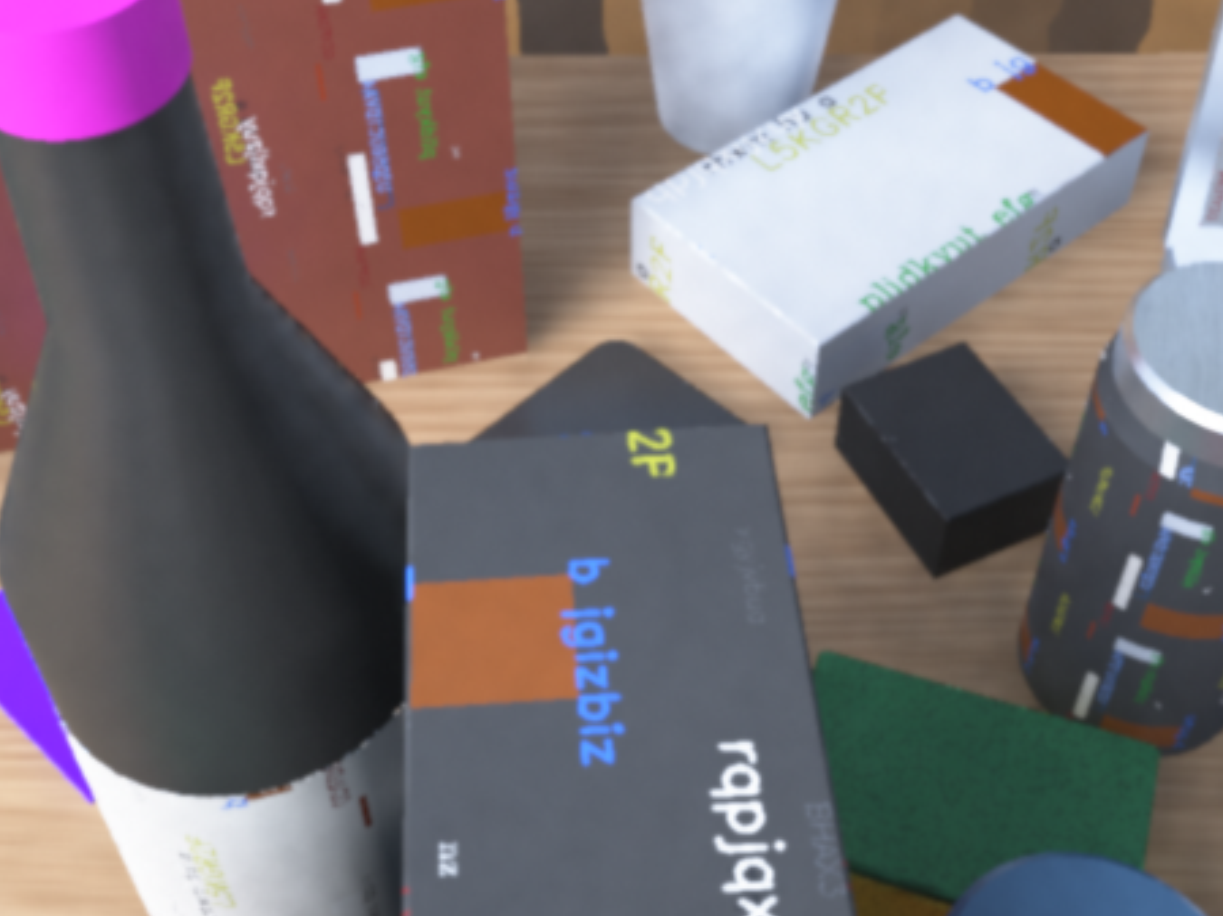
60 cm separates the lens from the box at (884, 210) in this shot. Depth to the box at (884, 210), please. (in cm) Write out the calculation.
Depth ≈ 60.0 cm (as stated)
Answer: 60.0 cm
